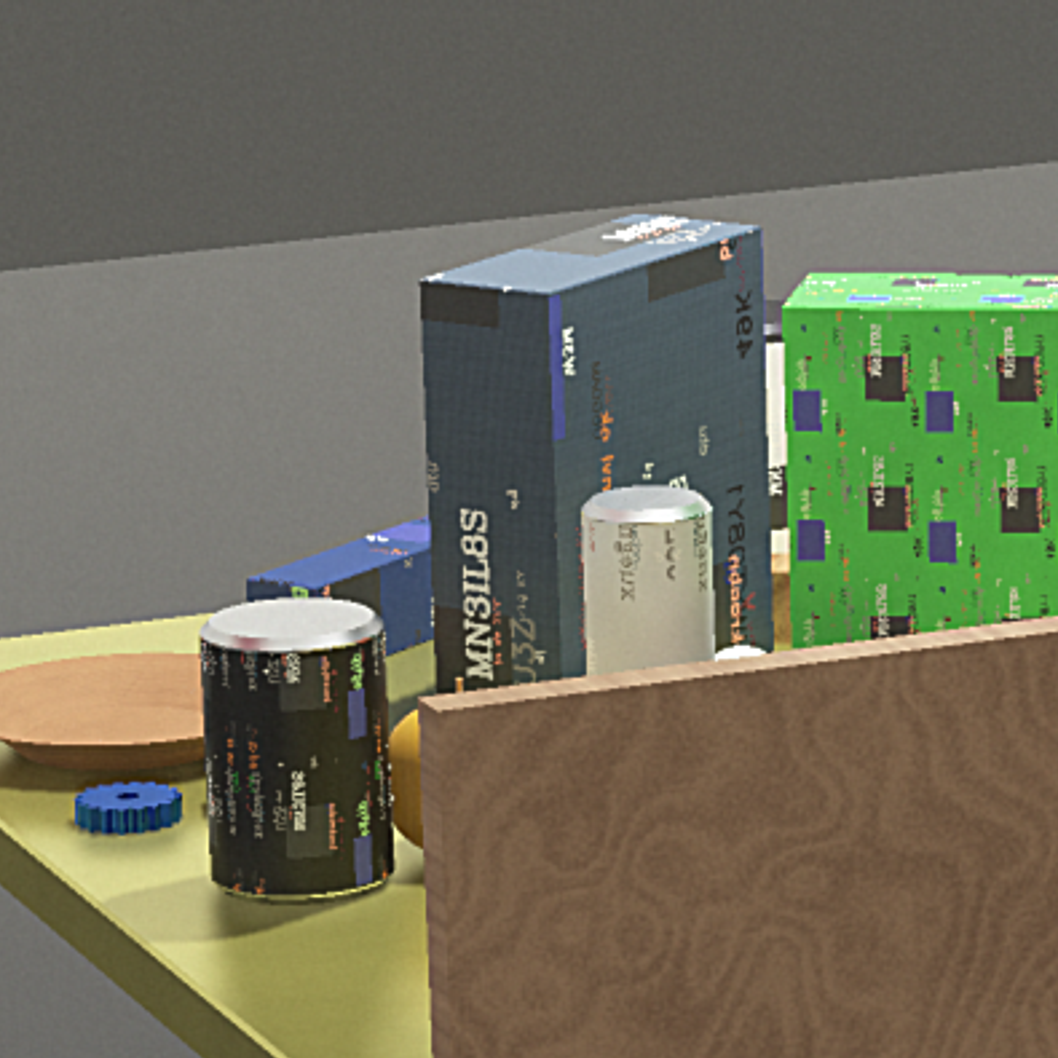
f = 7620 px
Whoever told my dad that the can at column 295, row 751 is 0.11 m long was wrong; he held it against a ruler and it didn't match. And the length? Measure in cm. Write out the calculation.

Distance ≈ 304.7 cm
Edge pixels: (290, 598), (304, 903)
Size in the image = √((304 − 290)² + (903 − 598)²) = 305 px
True size = distance × size in the image ÷ focal length = 304.7 × 305 ÷ 7620 = 12.2 cm
